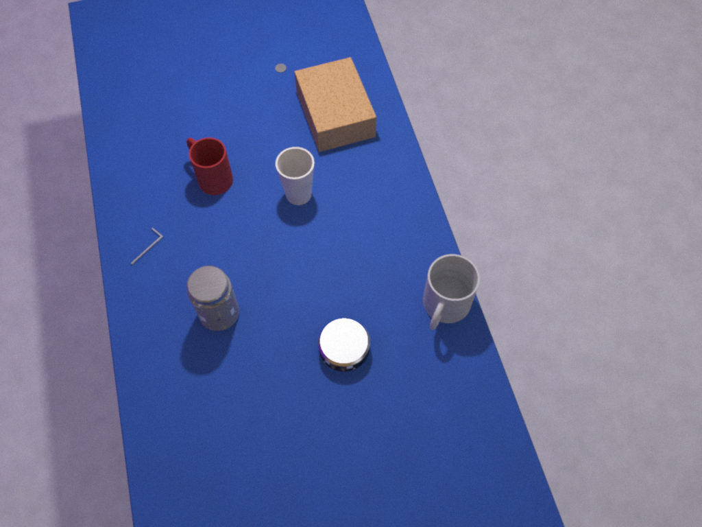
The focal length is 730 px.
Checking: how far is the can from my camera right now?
I'd say 117.9 centimetres.
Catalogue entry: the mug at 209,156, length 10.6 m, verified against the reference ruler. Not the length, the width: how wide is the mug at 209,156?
Something like 6.3 centimetres.
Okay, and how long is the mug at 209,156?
Roughly 10.6 centimetres. The 10.6 m figure must have the wrong number or unit.
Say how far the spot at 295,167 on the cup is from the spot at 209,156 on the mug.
The distance is about 16.6 centimetres.
